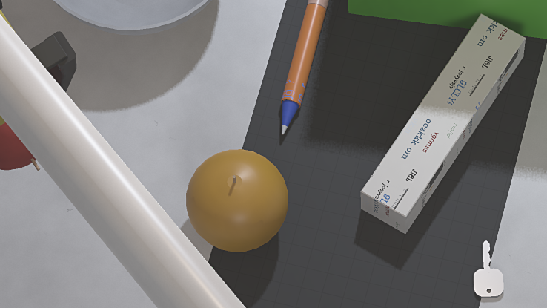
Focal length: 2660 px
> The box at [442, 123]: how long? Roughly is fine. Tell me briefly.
0.2 metres, roughly.
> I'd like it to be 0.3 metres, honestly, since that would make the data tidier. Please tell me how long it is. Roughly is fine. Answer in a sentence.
It measures roughly 0.2 metres.
